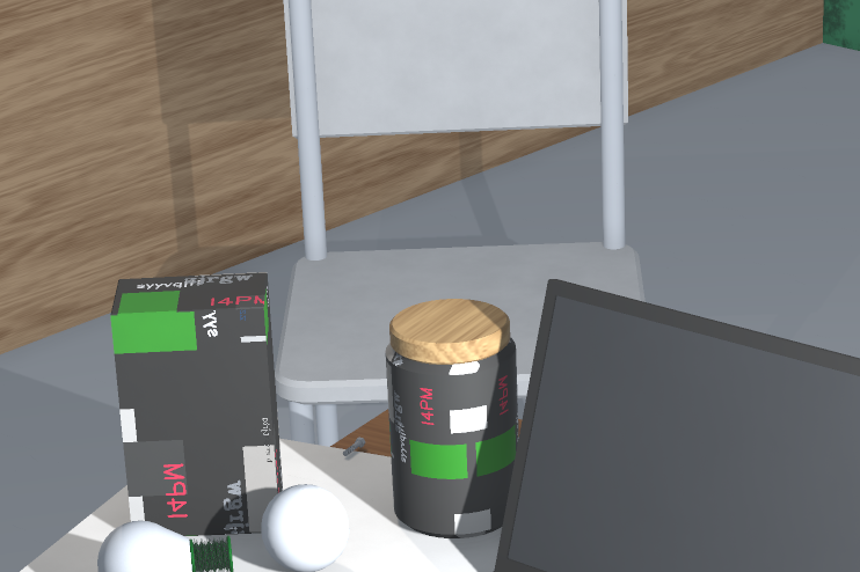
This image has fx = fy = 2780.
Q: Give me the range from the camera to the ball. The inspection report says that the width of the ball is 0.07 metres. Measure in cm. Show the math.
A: Physical size = 7.0 cm (from the question)
Opposite edges: (274, 497), (335, 558)
Apparent size = sqrt((335 - 274)**2 + (558 - 497)**2) = 86 px
Depth = focal length * physical size / apparent size = 2780 * 7.0 / 86 = 226.3 cm
